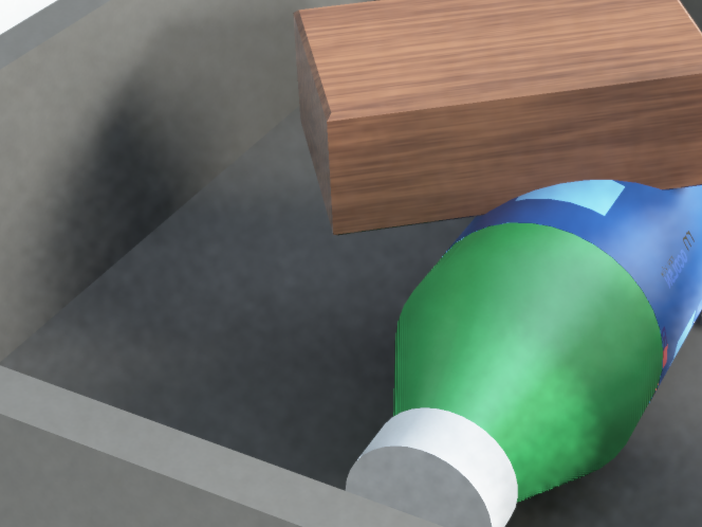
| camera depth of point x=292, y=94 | 19.3 in. |
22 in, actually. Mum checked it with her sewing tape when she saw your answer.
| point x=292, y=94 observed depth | 22 in. |
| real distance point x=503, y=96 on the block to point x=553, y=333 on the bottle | 2.4 in. |
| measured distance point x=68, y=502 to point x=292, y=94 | 11.4 in. |
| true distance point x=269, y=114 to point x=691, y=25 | 7 in. |
